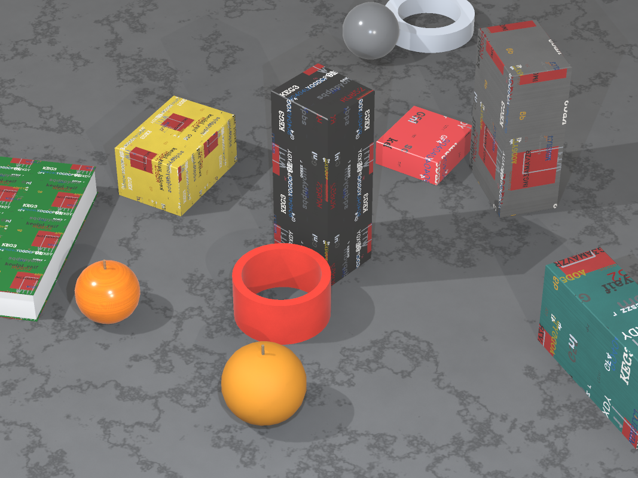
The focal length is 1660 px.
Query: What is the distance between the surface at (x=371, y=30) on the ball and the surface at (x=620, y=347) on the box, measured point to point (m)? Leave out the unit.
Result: 0.62
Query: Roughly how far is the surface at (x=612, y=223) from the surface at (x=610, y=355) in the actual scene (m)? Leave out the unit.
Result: 0.29
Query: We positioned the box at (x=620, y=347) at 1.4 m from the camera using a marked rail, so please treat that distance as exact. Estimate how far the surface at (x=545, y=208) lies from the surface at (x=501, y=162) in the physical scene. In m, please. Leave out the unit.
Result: 0.08
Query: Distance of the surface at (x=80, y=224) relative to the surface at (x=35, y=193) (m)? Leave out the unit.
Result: 0.05
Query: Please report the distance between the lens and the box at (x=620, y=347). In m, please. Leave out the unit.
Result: 1.4
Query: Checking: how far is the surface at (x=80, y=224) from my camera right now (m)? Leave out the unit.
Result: 1.67
